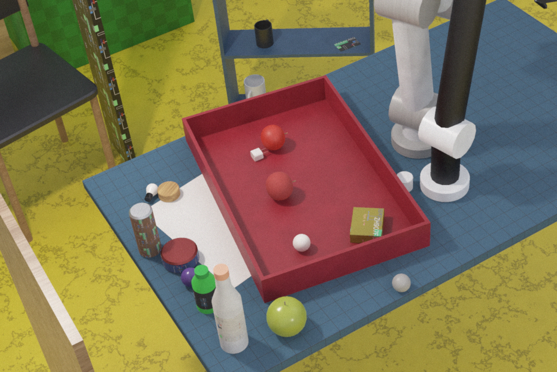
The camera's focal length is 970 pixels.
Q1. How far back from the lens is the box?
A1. 2.22 metres

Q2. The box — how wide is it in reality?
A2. 0.07 metres

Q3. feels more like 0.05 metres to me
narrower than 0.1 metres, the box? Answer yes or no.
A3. Yes

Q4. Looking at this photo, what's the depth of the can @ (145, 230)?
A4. 2.18 metres

